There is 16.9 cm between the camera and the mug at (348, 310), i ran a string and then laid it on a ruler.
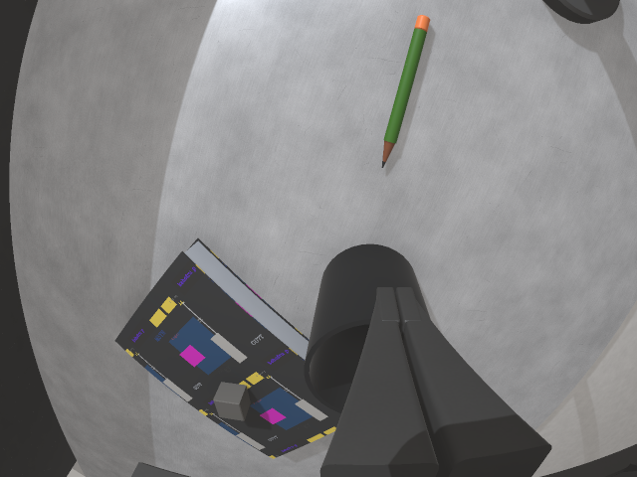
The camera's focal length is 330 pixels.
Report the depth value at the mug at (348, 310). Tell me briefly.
The distance from the camera to the mug at (348, 310) is 16.9 cm.
